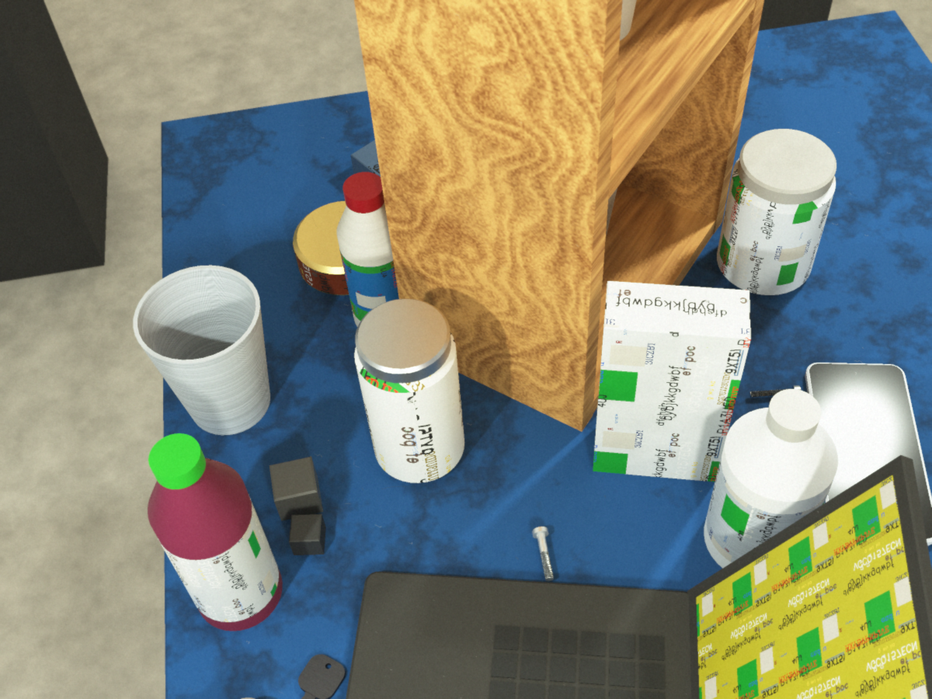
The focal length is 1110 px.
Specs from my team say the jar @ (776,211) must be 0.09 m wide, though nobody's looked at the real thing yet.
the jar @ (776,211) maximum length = 0.13 m
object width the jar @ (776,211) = 0.07 m
